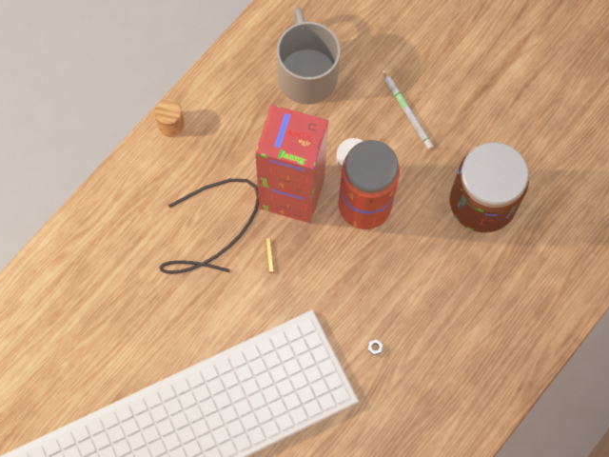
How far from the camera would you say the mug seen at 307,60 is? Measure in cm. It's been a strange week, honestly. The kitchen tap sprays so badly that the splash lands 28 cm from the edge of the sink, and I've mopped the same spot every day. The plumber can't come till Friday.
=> Approx. 173cm
